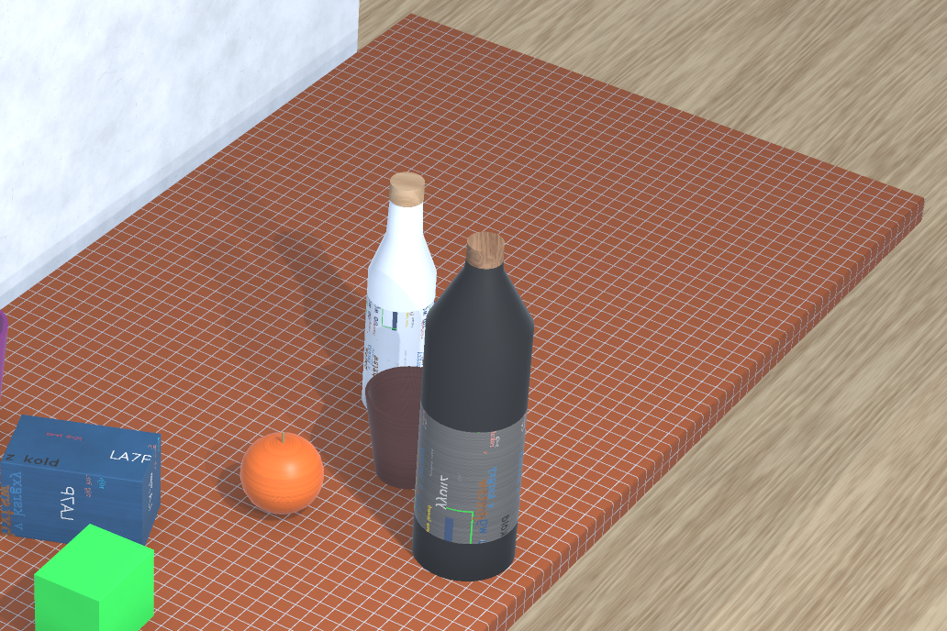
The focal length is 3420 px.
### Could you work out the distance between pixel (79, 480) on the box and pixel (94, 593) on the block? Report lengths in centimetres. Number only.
15

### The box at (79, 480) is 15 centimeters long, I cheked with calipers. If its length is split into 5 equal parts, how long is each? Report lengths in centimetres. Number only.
3

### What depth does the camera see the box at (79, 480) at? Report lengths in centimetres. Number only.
312

